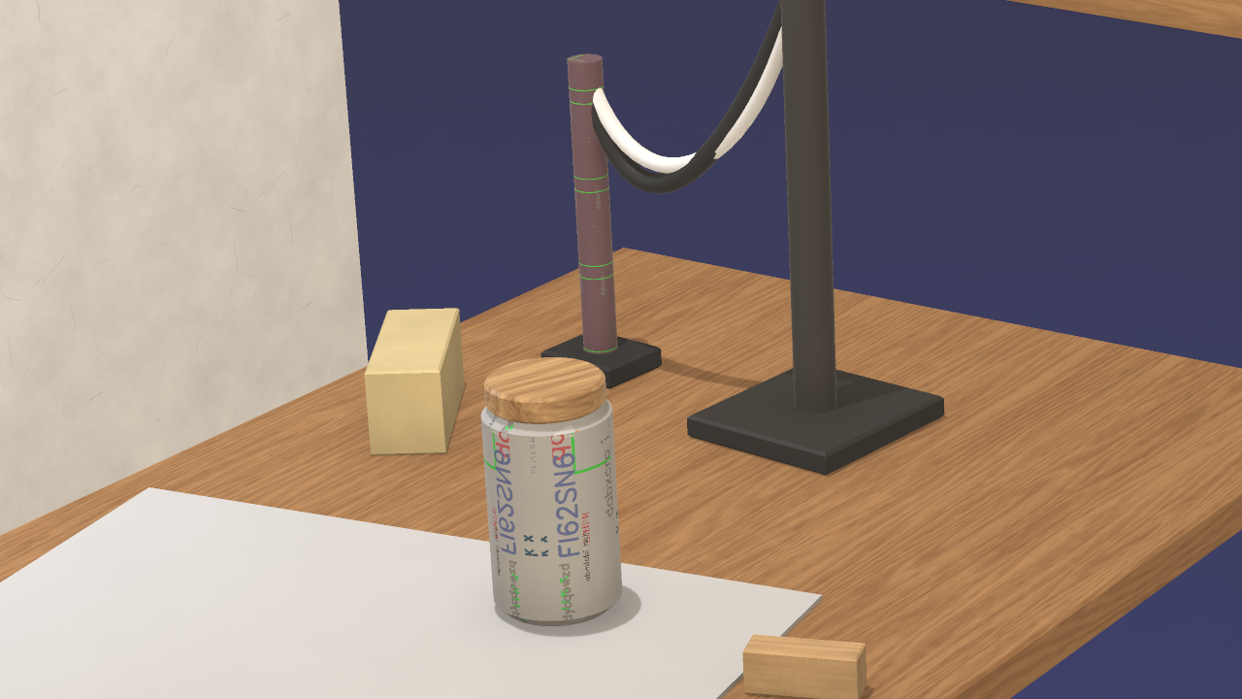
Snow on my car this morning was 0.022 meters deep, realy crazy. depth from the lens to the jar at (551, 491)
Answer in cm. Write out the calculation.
Real size ≈ 14.6 cm
Edge pixels: (543, 357), (558, 626)
Size in pixels = √((558 − 543)² + (626 − 357)²) = 269 px
Focal length ≈ 3310 px
Distance = focal length × real size / size in pixels = 3310 × 14.6 / 269 = 179.7 cm
